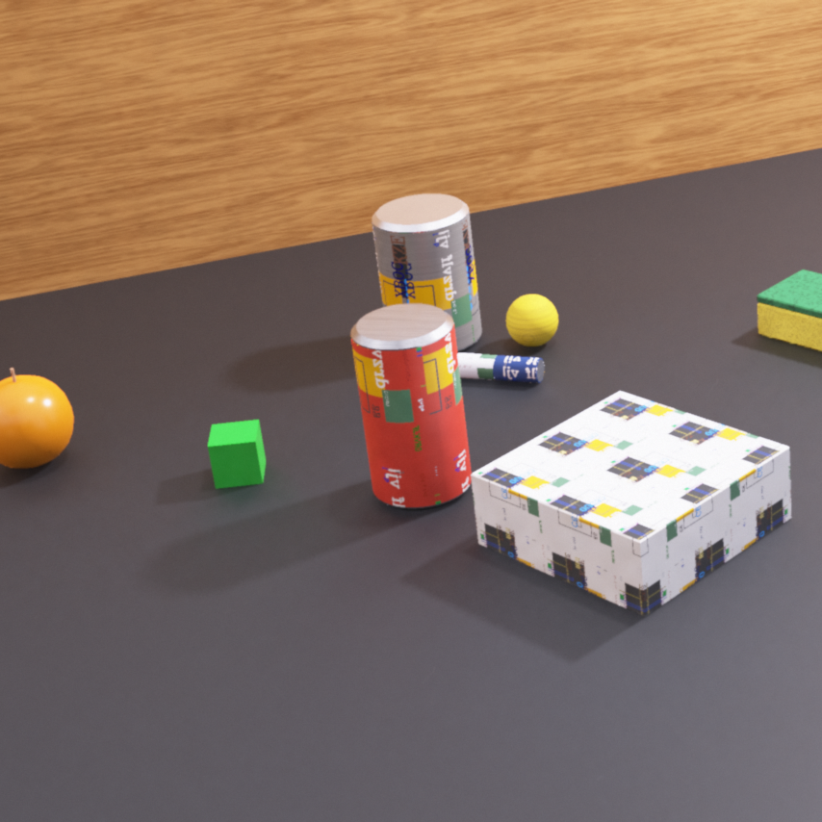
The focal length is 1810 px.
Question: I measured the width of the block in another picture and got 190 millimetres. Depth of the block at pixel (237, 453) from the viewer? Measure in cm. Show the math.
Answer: Actual span ≈ 3.7 cm
Edges: (210, 457), (263, 451)
Span in the image = √((263 - 210)² + (457 - 451)²) = 53 px
Depth = focal length · actual span / span in the image = 1810 · 3.7 / 53 = 126.4 cm
